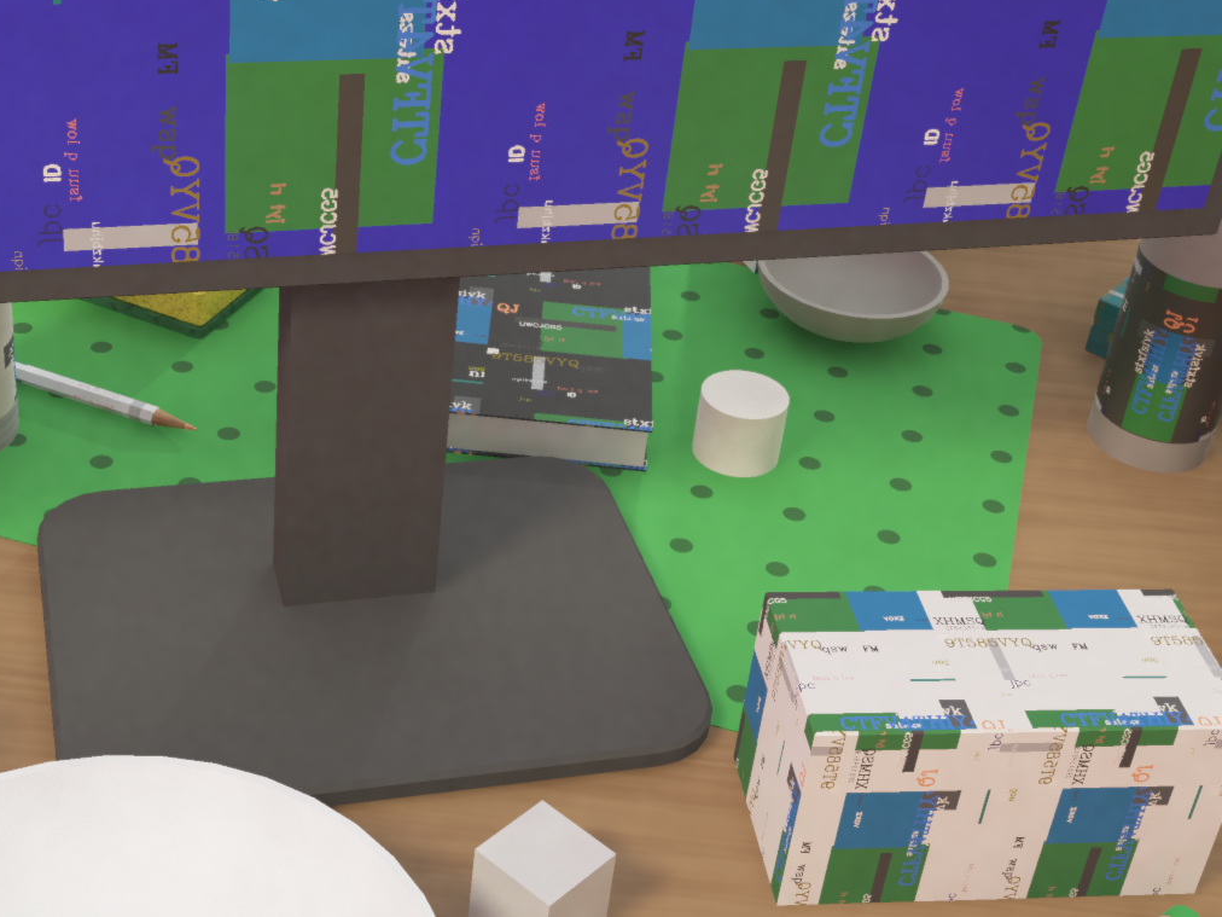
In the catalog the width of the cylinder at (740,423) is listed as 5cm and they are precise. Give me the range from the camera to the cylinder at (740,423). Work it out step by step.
Physical size ≈ 5.0 cm (your figure)
Edge pixels: (697, 416), (783, 431)
Size in the image = √((783 - 697)² + (431 - 416)²) = 87 px
Focal length ≈ 1980 px
Distance from the camera = focal length · physical size / size in the image = 1980 · 5.0 / 87 = 113.8 cm
